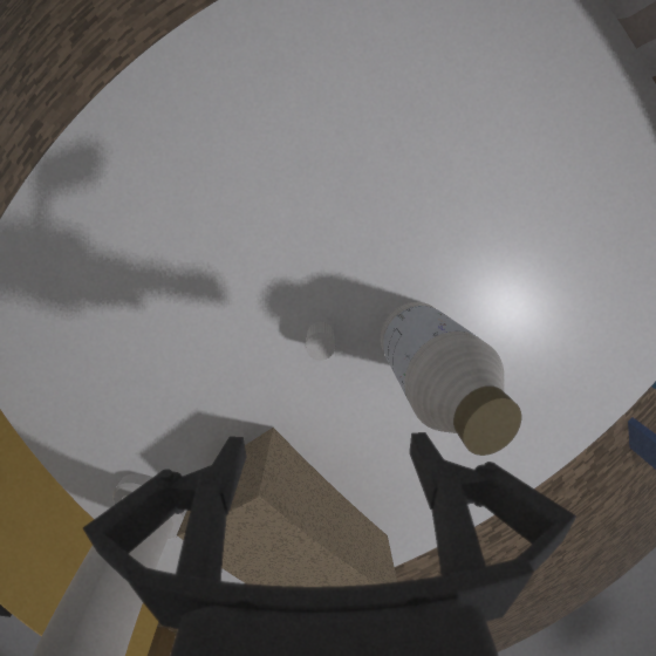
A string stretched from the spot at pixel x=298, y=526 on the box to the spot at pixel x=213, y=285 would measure 192mm.
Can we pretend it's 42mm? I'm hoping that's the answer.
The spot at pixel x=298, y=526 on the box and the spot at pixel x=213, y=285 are 192mm apart.
